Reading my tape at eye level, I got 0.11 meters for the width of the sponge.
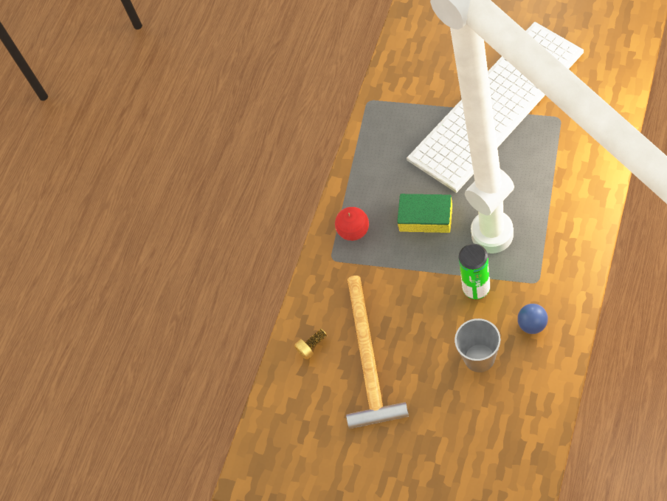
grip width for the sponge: 0.11 meters
